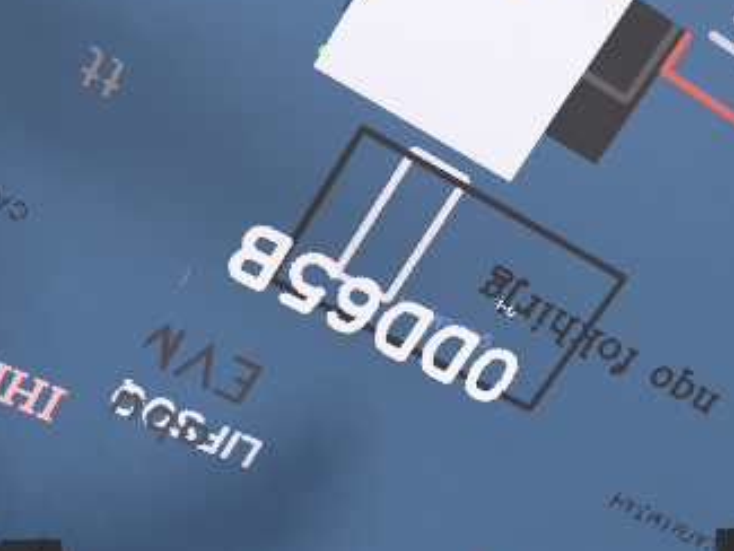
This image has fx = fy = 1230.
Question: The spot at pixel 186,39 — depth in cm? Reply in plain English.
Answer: Estimated at 32.1 centimeters.

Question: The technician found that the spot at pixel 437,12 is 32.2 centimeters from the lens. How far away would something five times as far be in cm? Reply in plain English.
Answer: Going by the figure you gave, it's 161 centimeters.

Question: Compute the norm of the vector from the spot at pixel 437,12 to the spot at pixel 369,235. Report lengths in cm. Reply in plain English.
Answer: It comes to 6.5 centimeters.

